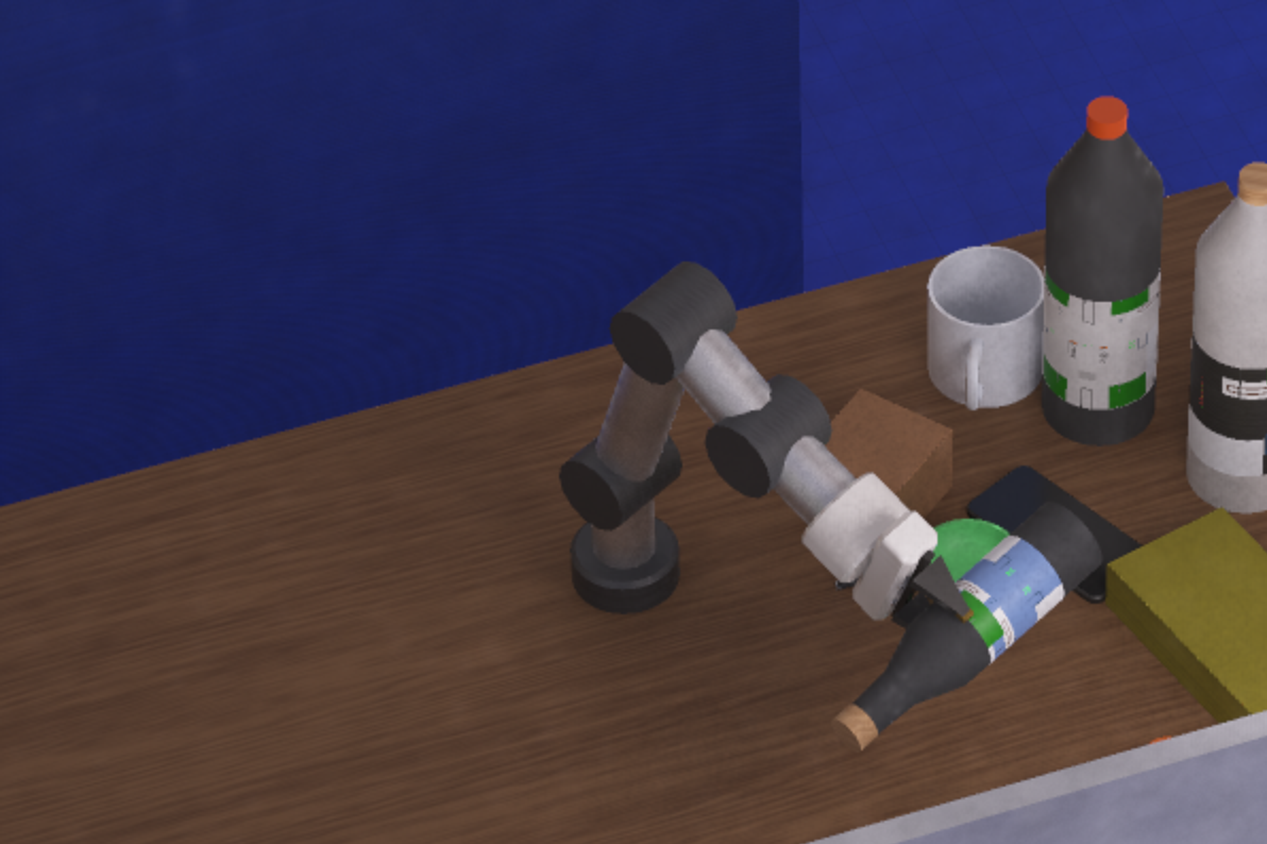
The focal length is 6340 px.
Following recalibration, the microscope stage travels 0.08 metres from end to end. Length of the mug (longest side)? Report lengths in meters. About 0.12 metres.
